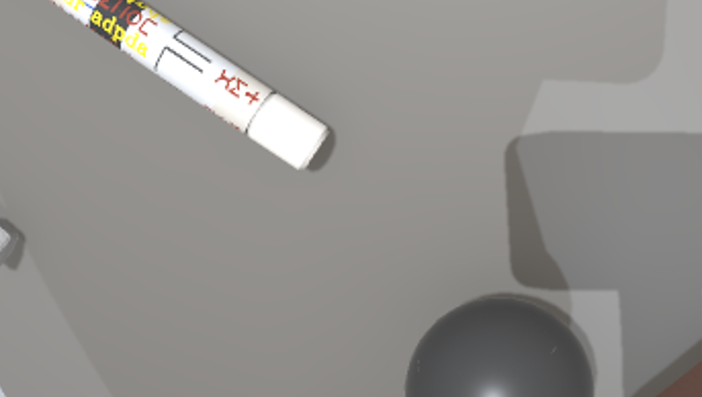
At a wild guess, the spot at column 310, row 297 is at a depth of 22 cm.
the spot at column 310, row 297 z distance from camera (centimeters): 17
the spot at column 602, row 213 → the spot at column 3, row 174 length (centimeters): 15
